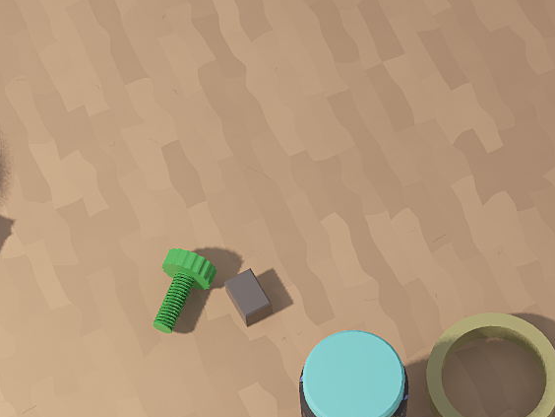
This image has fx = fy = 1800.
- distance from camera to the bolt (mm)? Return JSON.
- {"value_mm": 1307}
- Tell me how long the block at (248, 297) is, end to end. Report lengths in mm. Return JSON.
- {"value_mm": 37}
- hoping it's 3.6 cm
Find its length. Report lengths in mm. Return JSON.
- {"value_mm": 37}
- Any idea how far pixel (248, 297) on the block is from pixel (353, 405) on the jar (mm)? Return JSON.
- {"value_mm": 174}
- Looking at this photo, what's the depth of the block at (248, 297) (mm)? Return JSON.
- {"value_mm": 1307}
